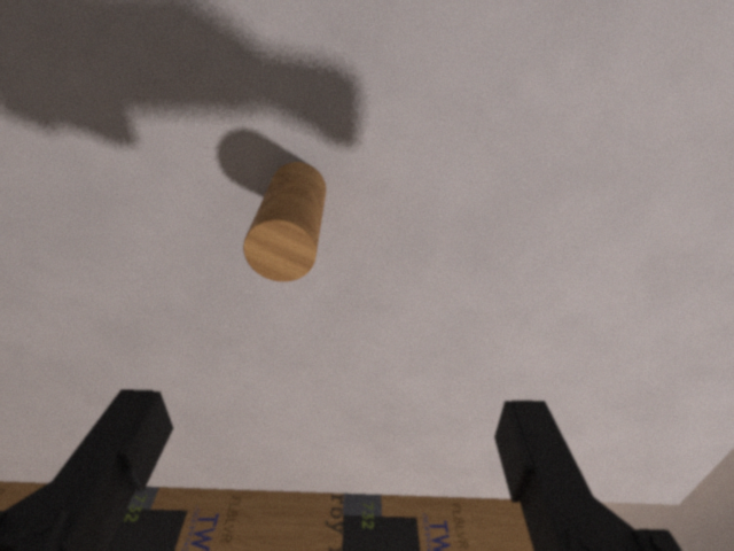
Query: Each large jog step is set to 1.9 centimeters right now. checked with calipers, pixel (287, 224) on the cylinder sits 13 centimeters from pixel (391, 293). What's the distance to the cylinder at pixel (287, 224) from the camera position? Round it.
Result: 18 centimeters.
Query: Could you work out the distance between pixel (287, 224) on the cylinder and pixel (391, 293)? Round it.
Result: 13 centimeters.
